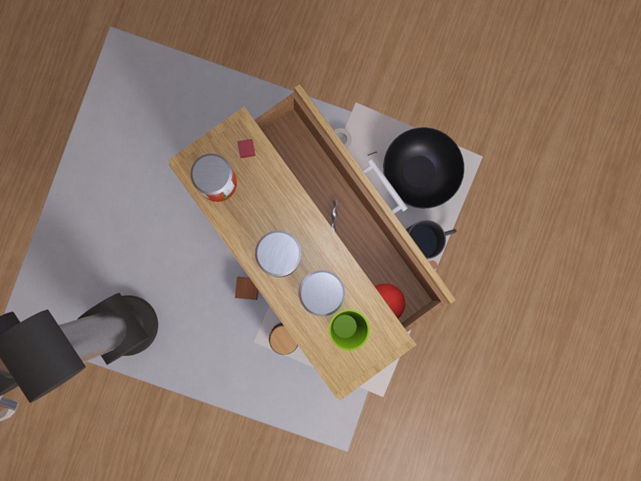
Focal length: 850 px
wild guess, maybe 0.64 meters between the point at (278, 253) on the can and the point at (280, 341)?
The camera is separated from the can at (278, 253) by 1.35 meters.
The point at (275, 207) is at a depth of 1.46 meters.
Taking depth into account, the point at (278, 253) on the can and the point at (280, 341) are 0.58 meters apart.
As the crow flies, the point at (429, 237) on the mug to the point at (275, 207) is 0.68 meters.
